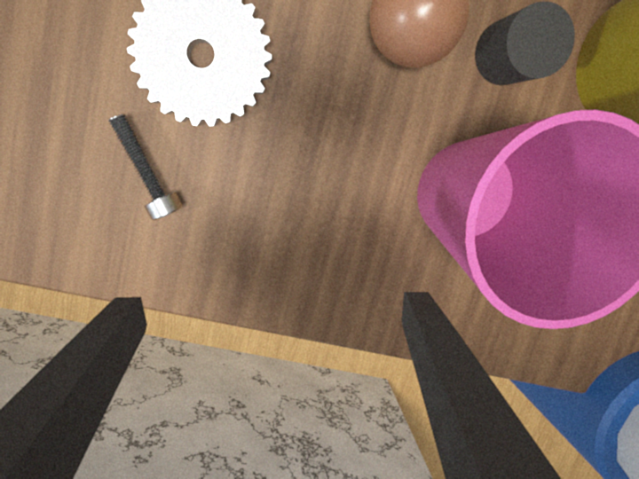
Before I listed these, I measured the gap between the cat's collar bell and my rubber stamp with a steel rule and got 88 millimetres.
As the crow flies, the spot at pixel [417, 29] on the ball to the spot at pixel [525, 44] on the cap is 49 millimetres.
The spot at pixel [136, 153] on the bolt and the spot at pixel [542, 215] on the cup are 184 millimetres apart.
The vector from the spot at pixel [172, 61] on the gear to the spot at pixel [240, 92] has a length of 30 millimetres.
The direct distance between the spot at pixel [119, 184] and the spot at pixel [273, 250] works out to 78 millimetres.
